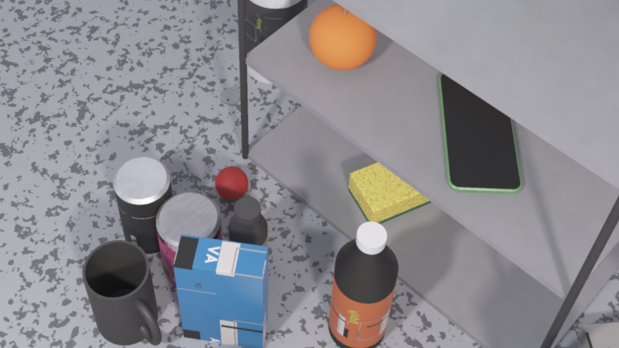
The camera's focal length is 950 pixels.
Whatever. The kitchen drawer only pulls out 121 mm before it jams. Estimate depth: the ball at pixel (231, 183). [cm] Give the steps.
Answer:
Real size ≈ 4.1 cm
Opposite edges: (215, 183), (247, 183)
Size in pixels = 247 − 215 = 32 px
Depth = focal length × real size / size in pixels = 950 × 4.1 / 32 = 121.7 cm
